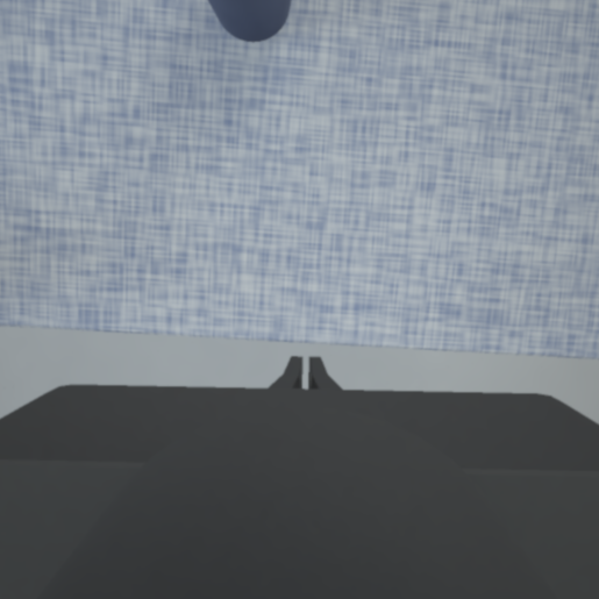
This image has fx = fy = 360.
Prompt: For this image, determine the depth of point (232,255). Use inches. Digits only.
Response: 9.4

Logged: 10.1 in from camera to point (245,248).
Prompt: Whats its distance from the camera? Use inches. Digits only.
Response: 10.1

